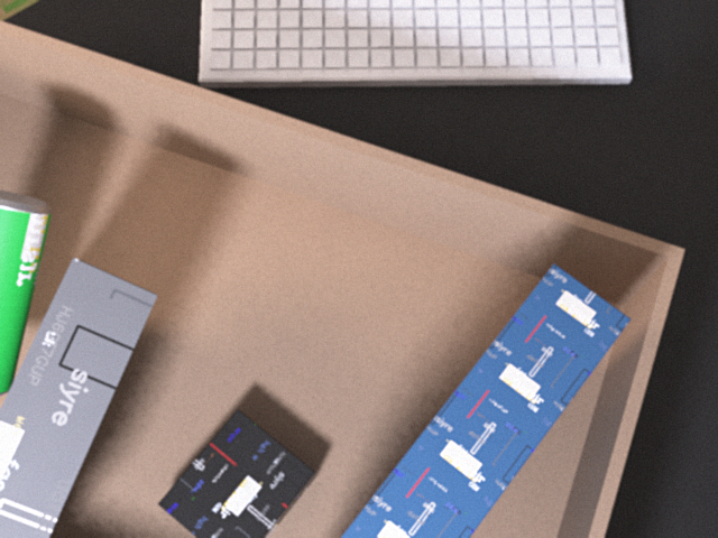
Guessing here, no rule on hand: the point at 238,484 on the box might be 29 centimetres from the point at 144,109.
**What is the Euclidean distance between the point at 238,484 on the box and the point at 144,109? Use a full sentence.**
A string stretched from the point at 238,484 on the box to the point at 144,109 would measure 28.8 centimetres.

